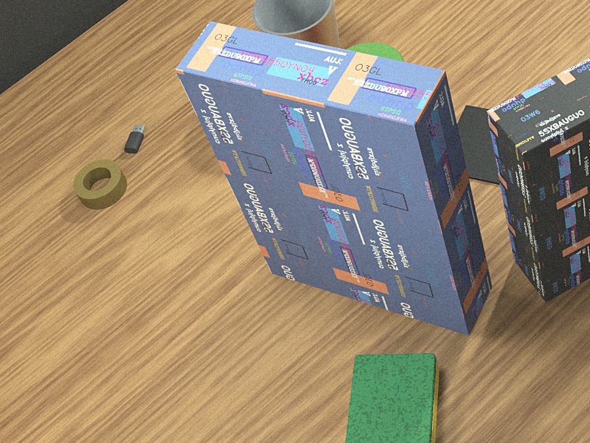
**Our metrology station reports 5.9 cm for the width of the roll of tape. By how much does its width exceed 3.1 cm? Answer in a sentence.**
It works out to 2.8 cm.

